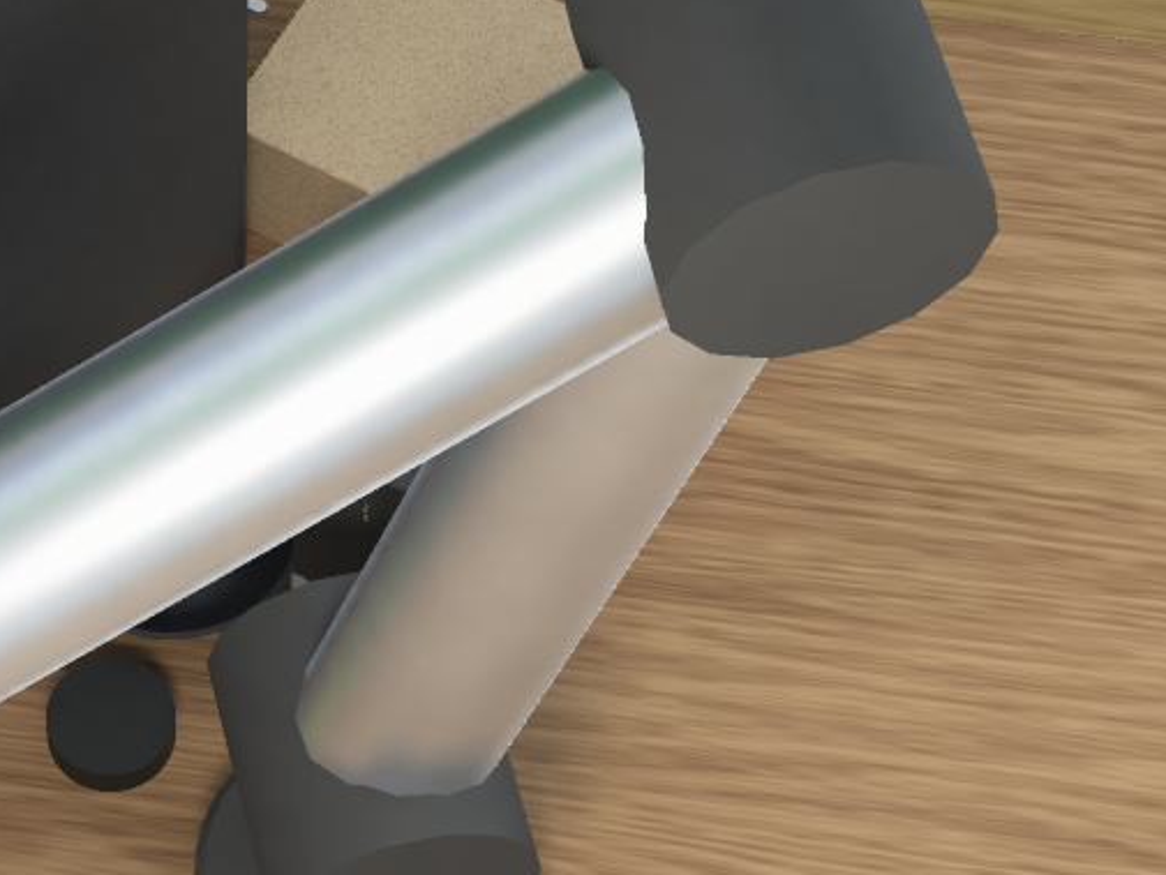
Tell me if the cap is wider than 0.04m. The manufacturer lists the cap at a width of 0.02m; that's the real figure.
No
